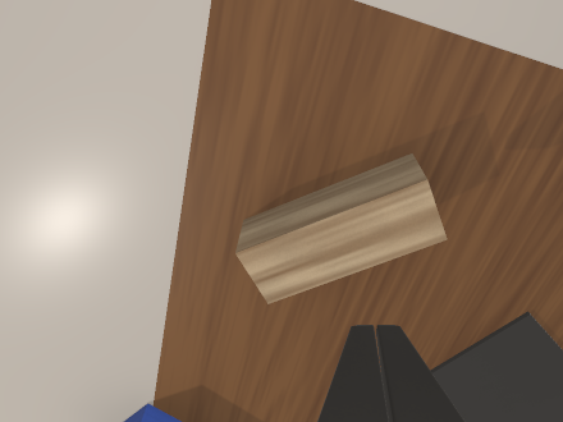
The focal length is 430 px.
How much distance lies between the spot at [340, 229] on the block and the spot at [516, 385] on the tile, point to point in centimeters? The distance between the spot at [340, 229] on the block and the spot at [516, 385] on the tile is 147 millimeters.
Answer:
14.7
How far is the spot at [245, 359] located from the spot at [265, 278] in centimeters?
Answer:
7.3
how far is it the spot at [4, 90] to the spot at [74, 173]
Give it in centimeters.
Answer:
3.3
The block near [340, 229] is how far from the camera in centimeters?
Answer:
14.6
